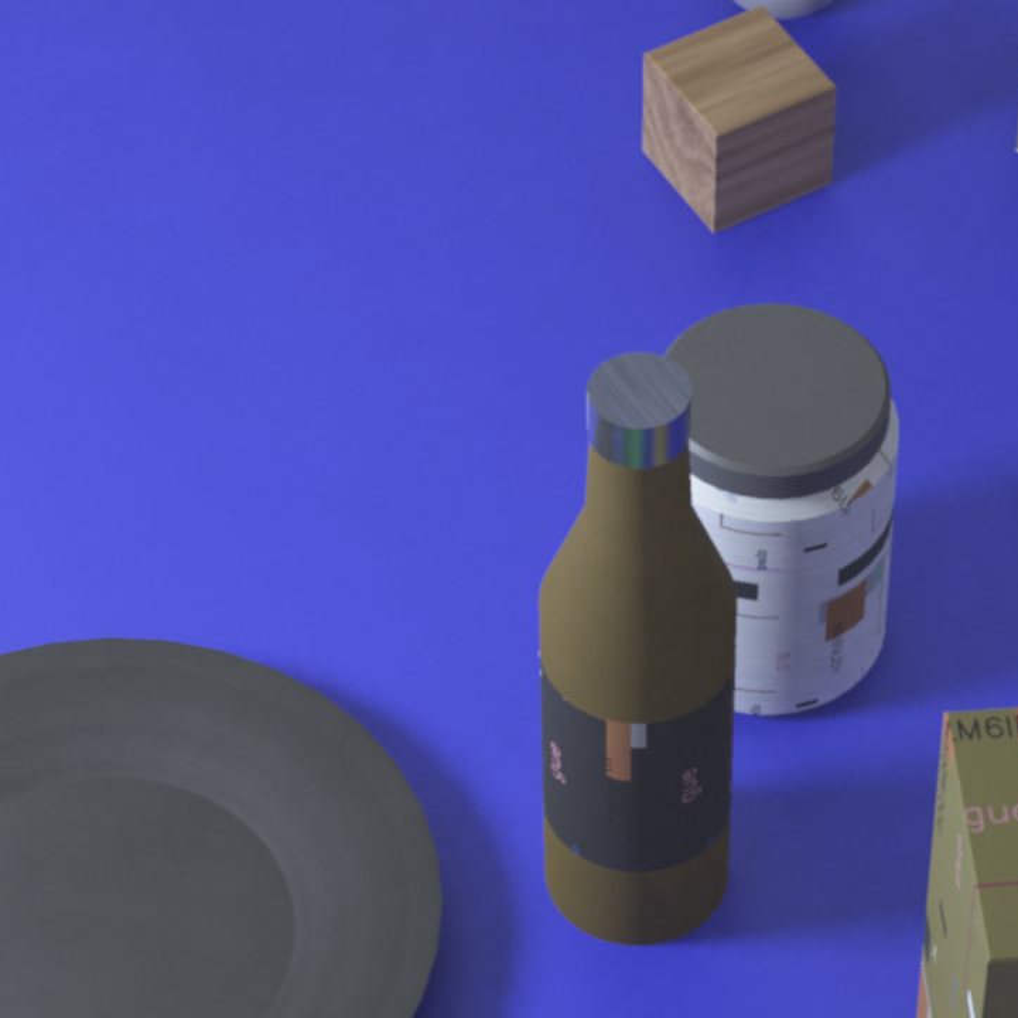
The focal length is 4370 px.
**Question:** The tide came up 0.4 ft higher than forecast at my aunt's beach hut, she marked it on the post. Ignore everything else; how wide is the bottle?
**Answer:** 0.2 ft, roughly.

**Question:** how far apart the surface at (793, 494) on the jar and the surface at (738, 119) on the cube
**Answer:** Close to 0.8 ft.

